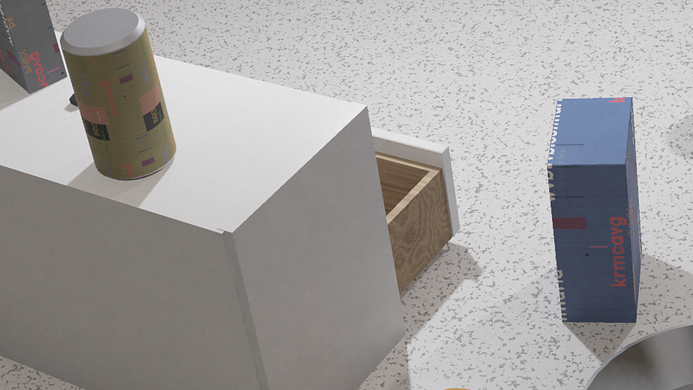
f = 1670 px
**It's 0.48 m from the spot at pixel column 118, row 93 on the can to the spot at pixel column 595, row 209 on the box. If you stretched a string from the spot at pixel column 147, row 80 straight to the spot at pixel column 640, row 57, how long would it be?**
approx. 0.83 m

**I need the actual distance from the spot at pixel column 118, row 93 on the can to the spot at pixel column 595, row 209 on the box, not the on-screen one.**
0.48 m

